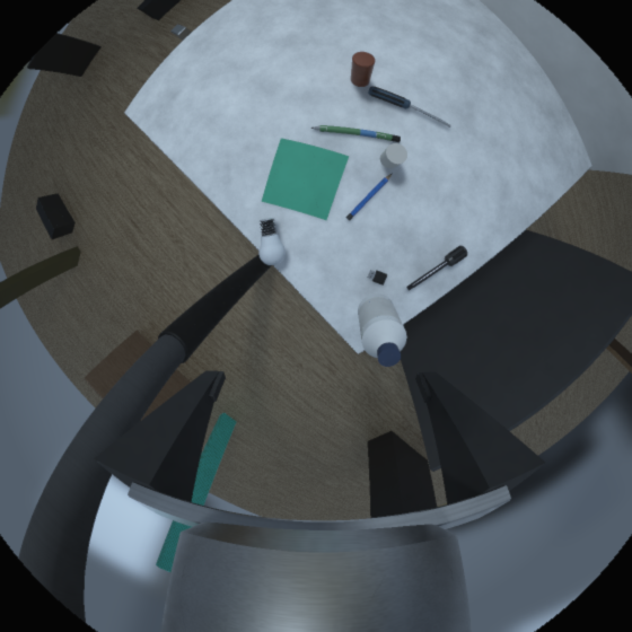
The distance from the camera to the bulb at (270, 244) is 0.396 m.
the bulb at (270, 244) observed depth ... 0.396 m
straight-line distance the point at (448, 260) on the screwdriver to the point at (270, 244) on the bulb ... 0.329 m
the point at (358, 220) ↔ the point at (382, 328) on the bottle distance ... 0.199 m
